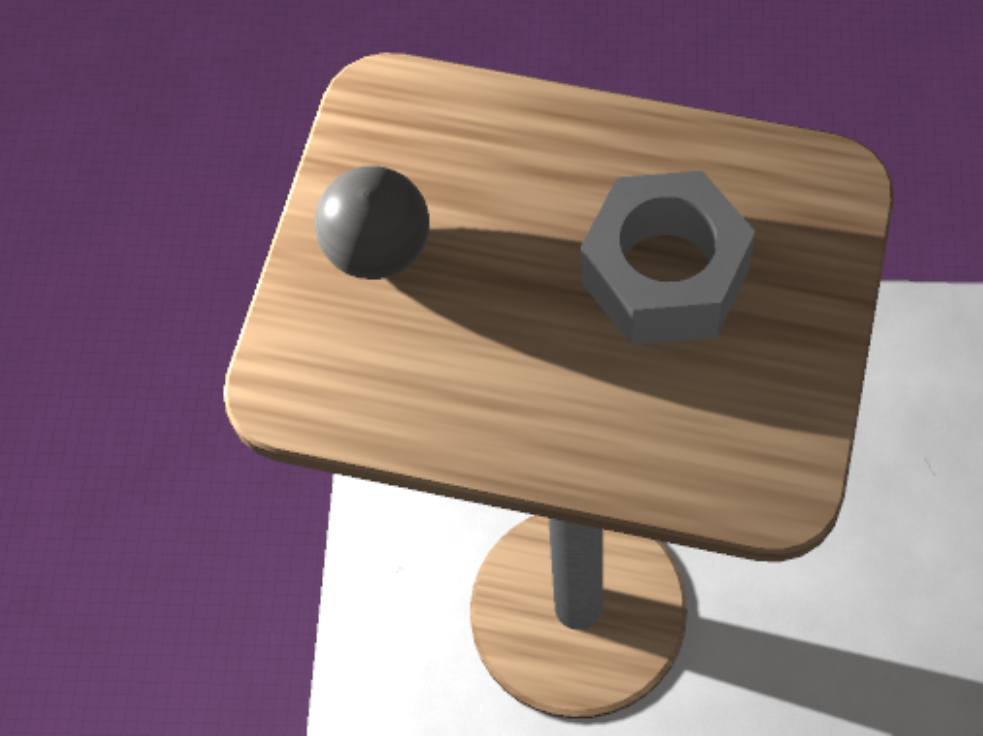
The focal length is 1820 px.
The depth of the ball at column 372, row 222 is 45 centimeters.
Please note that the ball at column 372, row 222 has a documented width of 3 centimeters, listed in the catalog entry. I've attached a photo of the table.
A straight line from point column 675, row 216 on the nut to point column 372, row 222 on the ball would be 8 centimeters long.
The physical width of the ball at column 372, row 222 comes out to 3 centimeters.
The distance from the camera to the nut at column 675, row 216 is 50 centimeters.
